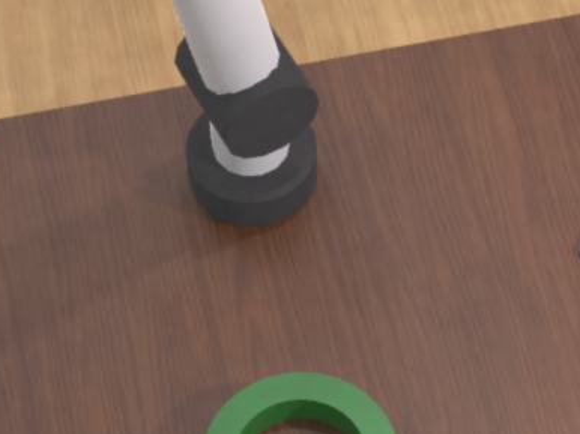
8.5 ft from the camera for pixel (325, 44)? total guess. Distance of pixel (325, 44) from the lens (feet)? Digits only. 7.6
